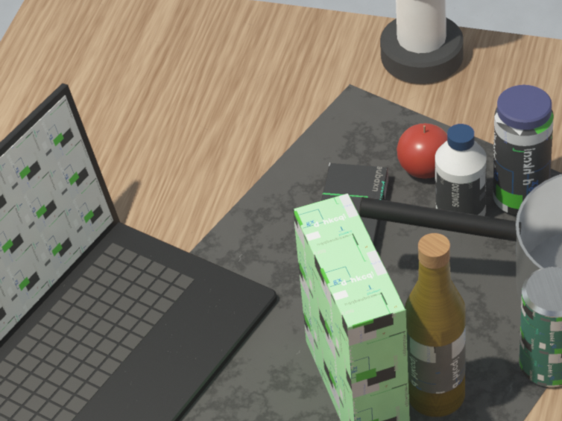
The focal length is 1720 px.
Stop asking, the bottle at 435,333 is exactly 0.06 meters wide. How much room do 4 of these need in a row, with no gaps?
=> 0.24 meters
